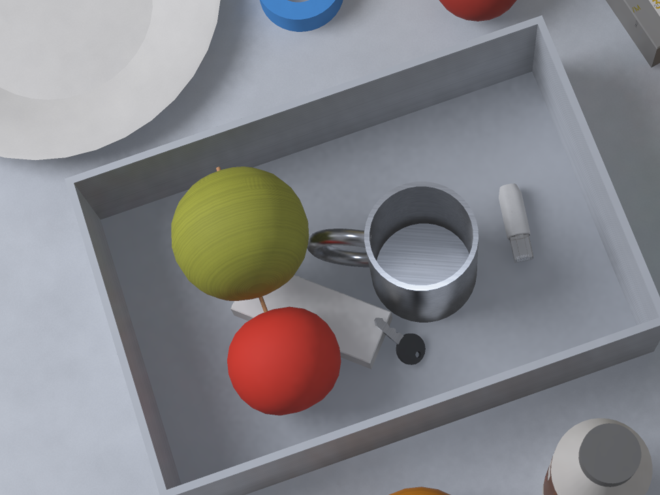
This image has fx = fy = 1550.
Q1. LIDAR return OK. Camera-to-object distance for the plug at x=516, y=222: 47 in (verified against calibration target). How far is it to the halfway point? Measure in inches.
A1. 23.5 in.

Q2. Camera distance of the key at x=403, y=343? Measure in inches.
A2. About 46.3 in.

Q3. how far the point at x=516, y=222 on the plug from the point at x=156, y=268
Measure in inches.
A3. About 11.2 in.

